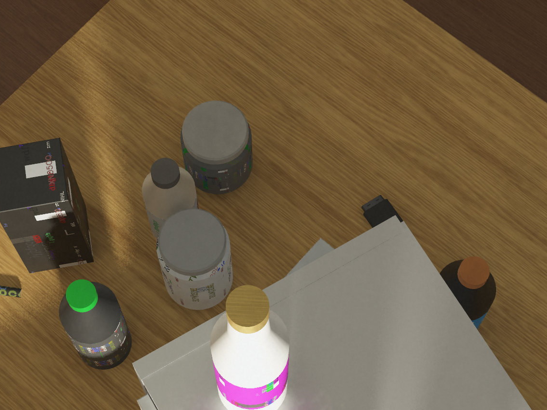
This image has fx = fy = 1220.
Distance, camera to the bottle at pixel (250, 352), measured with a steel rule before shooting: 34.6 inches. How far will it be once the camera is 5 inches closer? 29.6 inches
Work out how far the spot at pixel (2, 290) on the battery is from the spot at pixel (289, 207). 13.5 inches
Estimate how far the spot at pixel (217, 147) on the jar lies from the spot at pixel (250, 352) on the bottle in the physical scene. 19.6 inches
